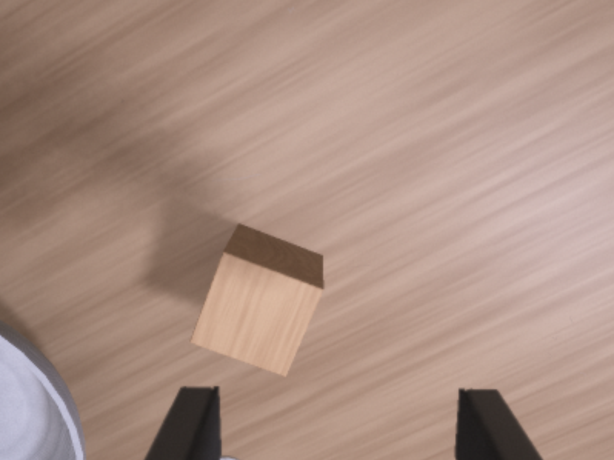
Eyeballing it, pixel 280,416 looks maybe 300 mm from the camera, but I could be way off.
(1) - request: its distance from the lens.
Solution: Around 262 mm.
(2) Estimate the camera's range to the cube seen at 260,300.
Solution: 201 mm from the camera.
